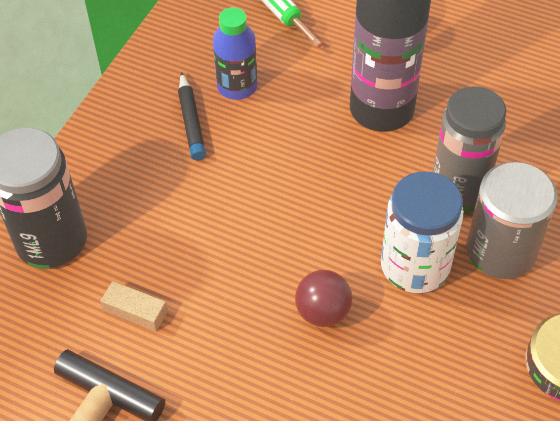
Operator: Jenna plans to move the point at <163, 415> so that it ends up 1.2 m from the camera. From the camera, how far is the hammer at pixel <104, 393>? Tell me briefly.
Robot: Roughly 0.969 m.
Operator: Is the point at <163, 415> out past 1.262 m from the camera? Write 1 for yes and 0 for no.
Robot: 0
